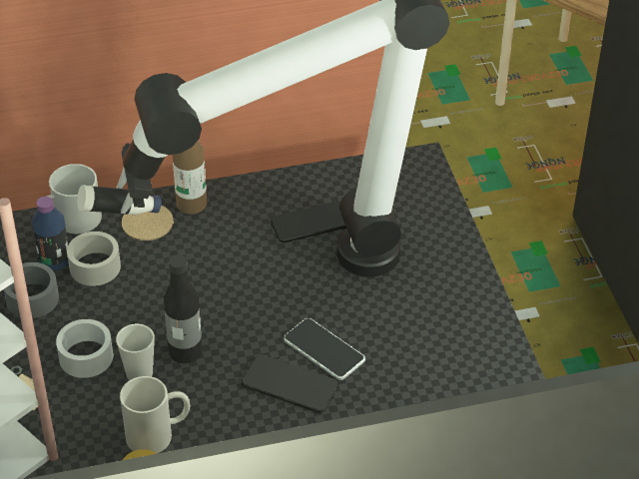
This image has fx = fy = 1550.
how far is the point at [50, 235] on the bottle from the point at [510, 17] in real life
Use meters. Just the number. 1.97
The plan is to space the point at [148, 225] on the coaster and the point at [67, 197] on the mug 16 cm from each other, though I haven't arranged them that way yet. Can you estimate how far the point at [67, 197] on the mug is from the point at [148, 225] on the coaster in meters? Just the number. 0.17
